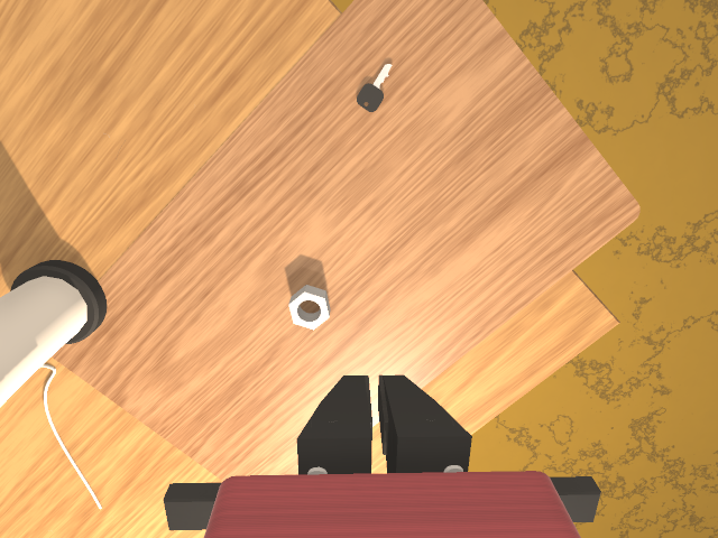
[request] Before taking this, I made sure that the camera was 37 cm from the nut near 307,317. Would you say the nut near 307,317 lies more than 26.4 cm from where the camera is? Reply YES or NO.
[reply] YES
